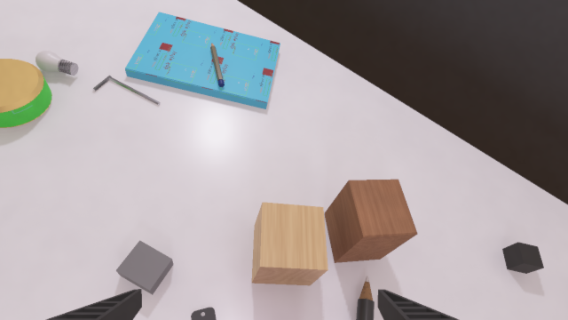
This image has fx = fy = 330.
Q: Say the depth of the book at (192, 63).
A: Relative to the camera, the book at (192, 63) sits at a depth of 48.5 cm.
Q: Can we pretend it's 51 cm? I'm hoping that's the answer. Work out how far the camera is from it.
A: The scene depth at the book at (192, 63) is 48.5 cm.
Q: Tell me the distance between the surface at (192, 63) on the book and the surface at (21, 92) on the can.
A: The Euclidean distance from the surface at (192, 63) on the book to the surface at (21, 92) on the can measures 20.6 cm.
